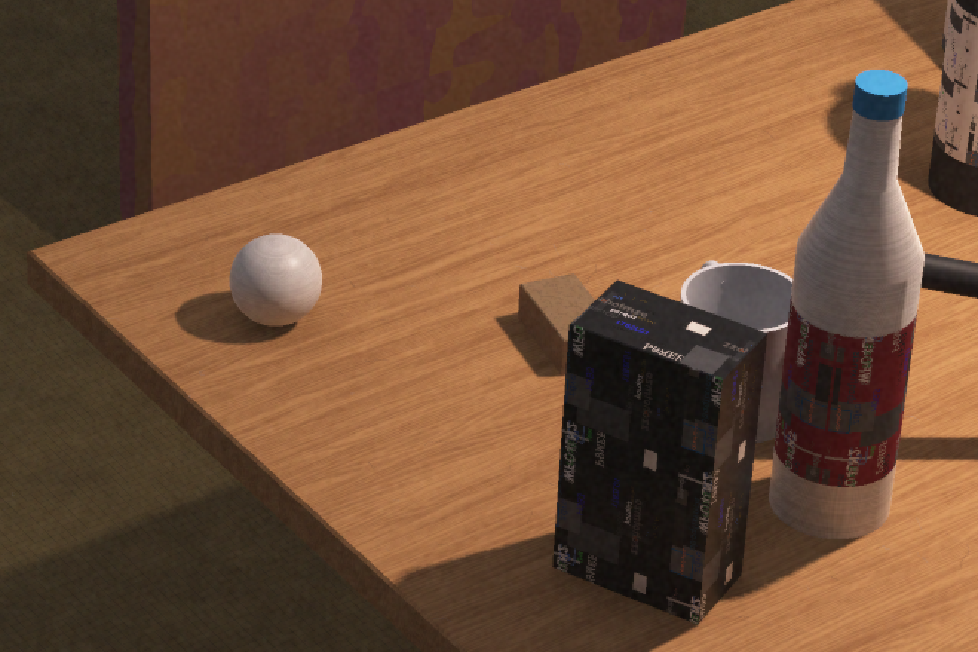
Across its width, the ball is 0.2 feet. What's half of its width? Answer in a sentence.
That comes to 0.1 feet.
